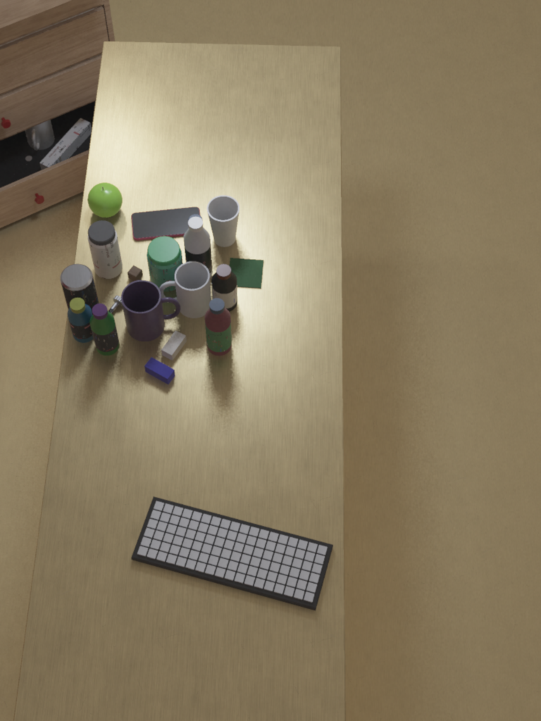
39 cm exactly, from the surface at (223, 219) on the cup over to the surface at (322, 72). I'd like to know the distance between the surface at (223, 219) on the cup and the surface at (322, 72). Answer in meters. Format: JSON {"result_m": 0.39}
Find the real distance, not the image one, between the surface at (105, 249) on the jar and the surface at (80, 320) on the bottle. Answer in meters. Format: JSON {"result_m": 0.12}
